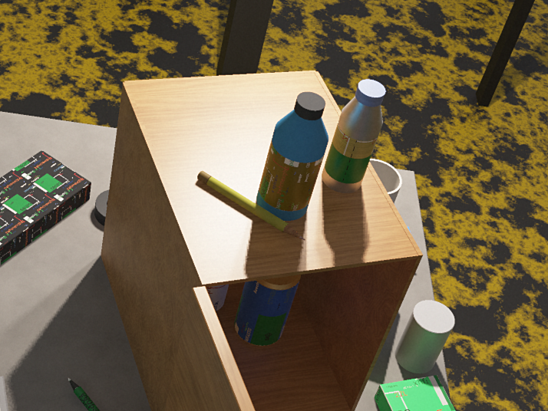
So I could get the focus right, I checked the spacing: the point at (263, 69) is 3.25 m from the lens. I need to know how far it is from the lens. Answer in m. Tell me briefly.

3.25 m from the camera.

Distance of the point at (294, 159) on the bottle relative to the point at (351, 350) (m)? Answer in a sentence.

I get 0.35 m.

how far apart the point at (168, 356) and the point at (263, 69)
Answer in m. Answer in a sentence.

It comes to 2.11 m.

